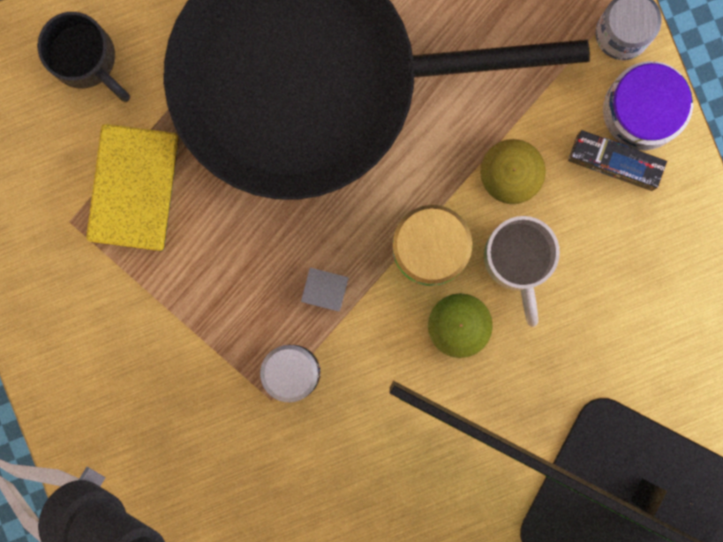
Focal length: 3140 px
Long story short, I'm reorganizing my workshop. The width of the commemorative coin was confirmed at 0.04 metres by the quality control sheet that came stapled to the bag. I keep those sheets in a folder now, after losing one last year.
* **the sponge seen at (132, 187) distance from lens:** 3.01 metres
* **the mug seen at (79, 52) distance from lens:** 3.04 metres
